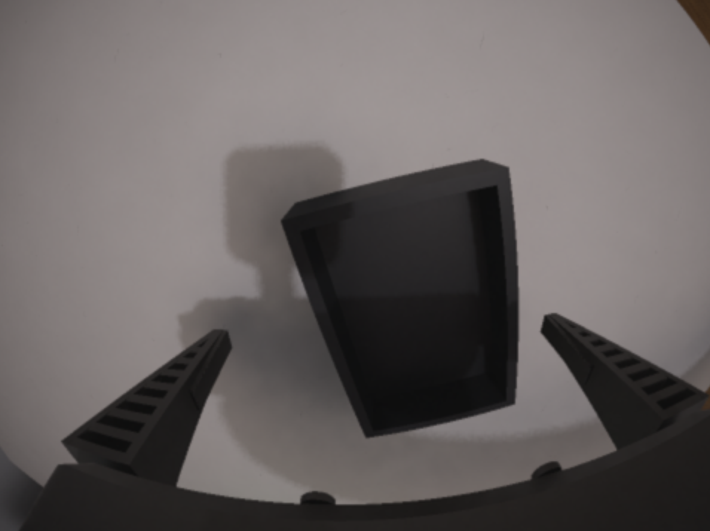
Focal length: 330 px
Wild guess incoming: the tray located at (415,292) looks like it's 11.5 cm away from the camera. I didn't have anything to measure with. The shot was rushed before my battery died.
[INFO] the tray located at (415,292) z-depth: 15.1 cm
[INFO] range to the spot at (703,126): 10.6 cm
